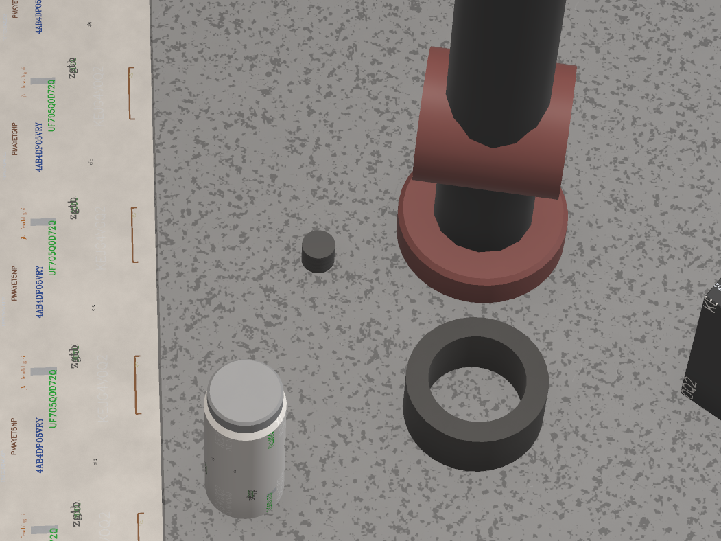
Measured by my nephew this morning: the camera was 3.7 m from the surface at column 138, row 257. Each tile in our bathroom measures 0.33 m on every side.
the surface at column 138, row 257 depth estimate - 3.7 m
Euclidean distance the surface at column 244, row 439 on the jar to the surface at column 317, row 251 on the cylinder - 0.27 m
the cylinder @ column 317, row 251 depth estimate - 2.55 m
